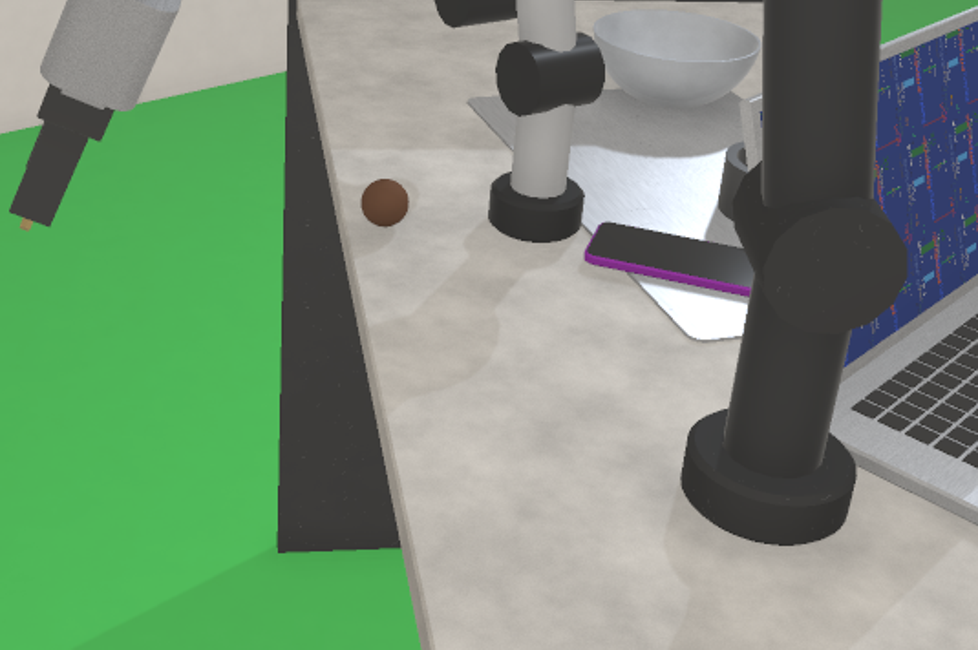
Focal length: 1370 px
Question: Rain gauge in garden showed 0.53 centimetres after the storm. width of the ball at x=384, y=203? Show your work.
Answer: Depth ≈ 112.1 cm
Edge pixels: (361, 202), (408, 202)
Size in pixels = 408 − 361 = 47 px
Real size = depth × size in pixels ÷ focal length = 112.1 × 47 ÷ 1370 = 3.8 cm
